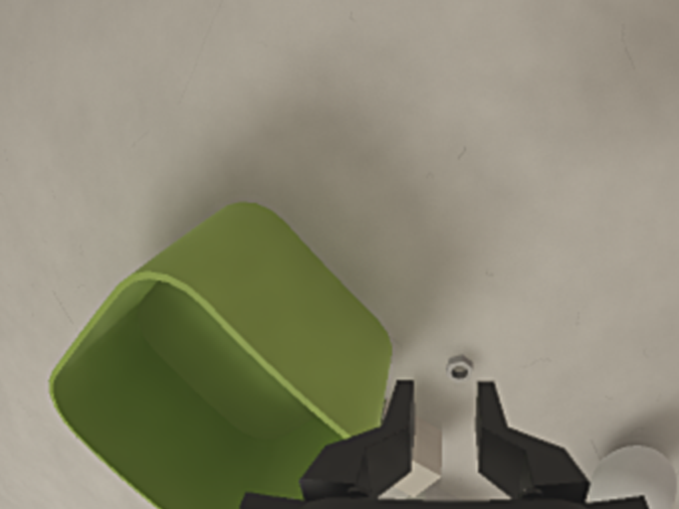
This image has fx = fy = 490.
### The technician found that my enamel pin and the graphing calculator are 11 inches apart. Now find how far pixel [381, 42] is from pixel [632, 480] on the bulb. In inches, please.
Around 10.3 inches.

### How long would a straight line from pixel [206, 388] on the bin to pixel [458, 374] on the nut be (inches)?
About 6 inches.

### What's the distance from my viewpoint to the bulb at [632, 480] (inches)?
Estimated at 8.7 inches.

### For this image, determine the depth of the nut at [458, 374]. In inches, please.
10 inches, roughly.

